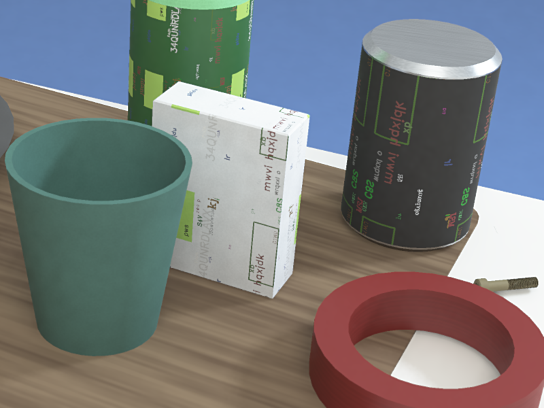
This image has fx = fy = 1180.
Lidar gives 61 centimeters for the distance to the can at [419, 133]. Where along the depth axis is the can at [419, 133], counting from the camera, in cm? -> 61 centimeters
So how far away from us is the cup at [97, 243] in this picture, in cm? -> 50.4 centimeters
